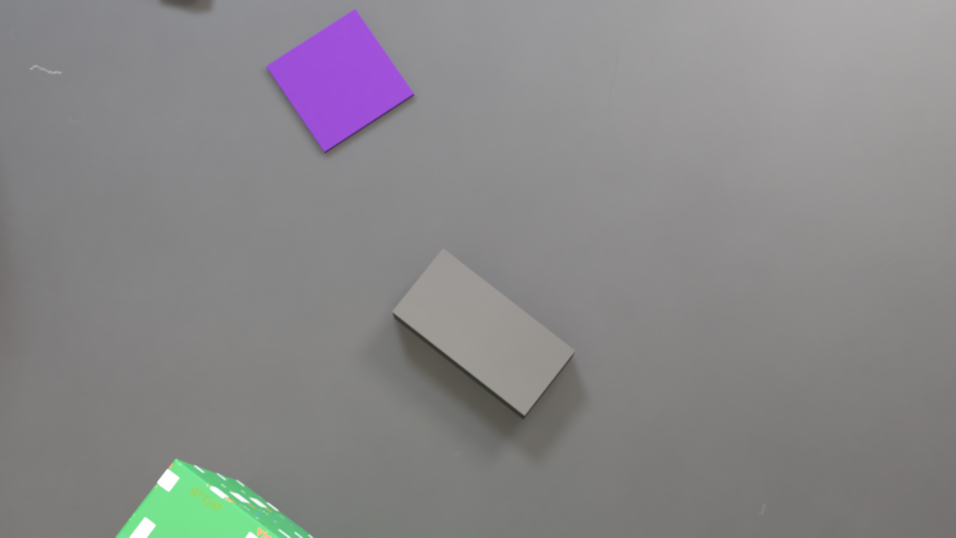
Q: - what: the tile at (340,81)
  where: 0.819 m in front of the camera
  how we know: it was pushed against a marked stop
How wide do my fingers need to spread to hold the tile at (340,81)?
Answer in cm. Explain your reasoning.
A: Distance = 81.9 cm (your figure)
Opposite edges: (296, 110), (384, 51)
Span in pixels = √((384 − 296)² + (110 − 51)²) = 106 px
Focal length ≈ 1660 px
True span = distance × span in pixels / focal length = 81.9 × 106 / 1660 = 5.2 cm
